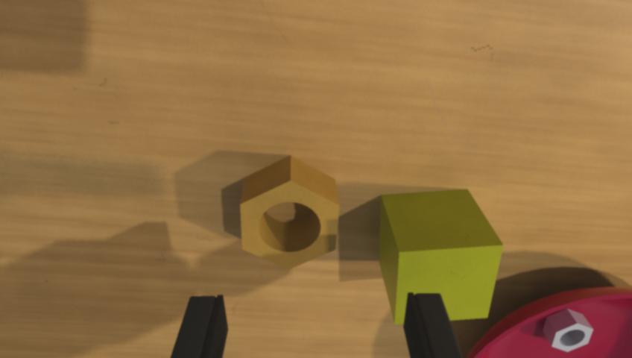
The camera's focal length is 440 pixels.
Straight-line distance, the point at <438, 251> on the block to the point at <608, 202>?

10 centimetres

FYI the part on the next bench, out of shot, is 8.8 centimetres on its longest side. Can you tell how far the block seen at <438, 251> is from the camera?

16.3 centimetres

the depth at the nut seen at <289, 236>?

19.2 centimetres

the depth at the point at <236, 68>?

16.3 centimetres

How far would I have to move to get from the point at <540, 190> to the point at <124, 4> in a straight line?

18.5 centimetres

